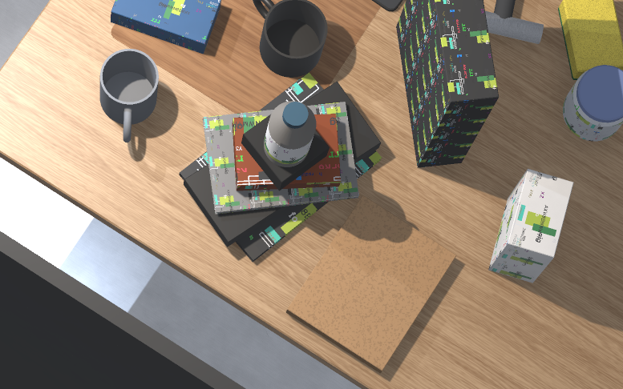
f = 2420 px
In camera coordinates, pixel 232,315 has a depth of 4.03m.
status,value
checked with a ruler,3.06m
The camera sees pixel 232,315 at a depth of 3.06m.
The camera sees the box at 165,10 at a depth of 2.38m.
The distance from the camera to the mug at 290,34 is 2.42m.
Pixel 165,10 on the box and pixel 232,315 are 0.76m apart.
